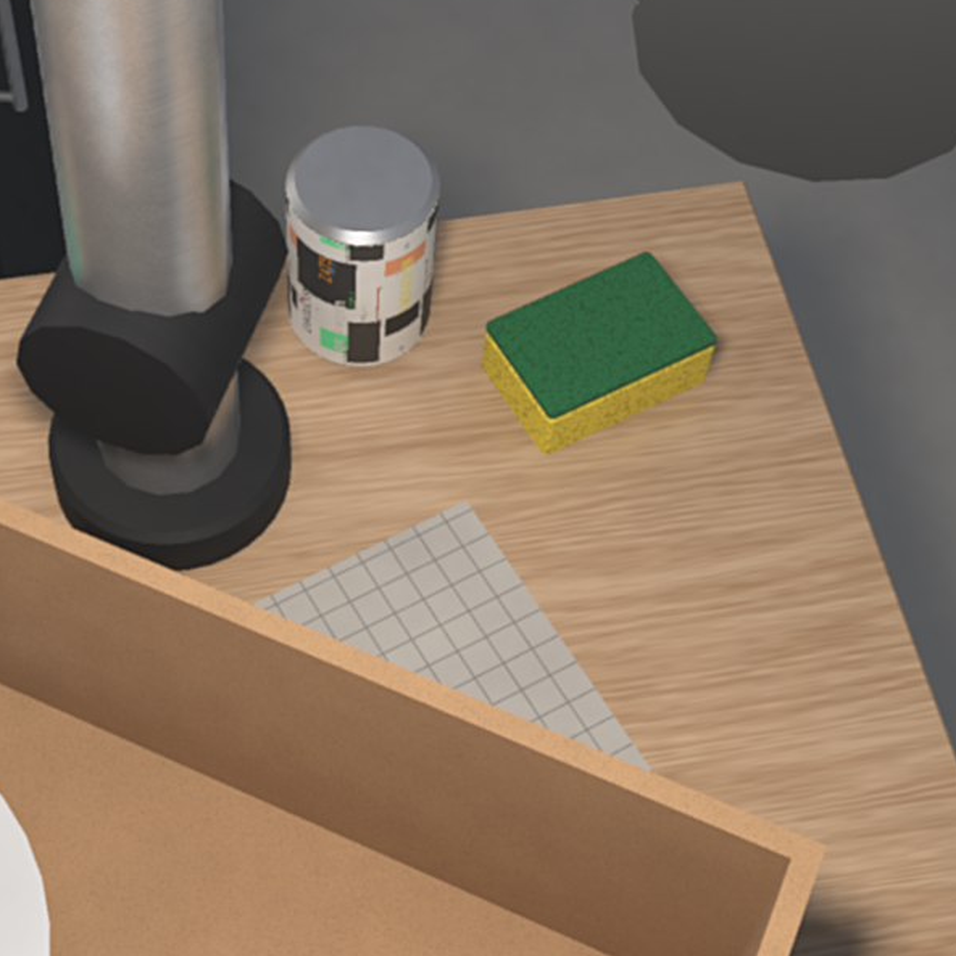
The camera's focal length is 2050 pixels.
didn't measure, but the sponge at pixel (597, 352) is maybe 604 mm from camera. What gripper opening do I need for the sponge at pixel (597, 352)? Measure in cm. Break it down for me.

Depth ~ 102.3 cm
Edges: (568, 285), (629, 416)
Span in the image = sqrt((629 - 568)**2 + (416 - 285)**2) = 145 px
Physical span = depth * span in the image / focal length = 102.3 * 145 / 2050 = 7.2 cm
